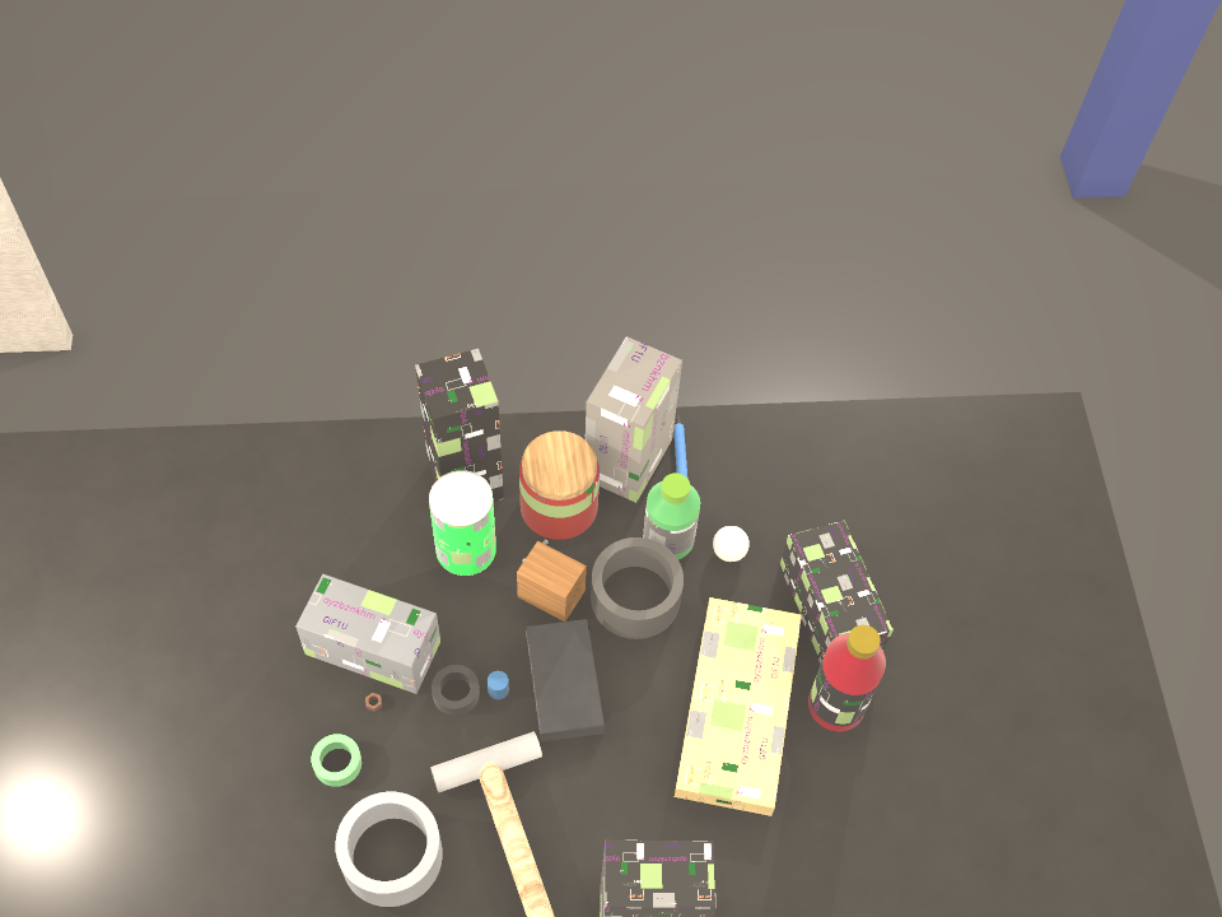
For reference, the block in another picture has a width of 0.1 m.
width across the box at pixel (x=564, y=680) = 0.06 m
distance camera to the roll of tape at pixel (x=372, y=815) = 1.49 m
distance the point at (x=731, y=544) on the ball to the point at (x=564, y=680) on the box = 0.24 m
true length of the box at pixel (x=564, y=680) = 0.12 m
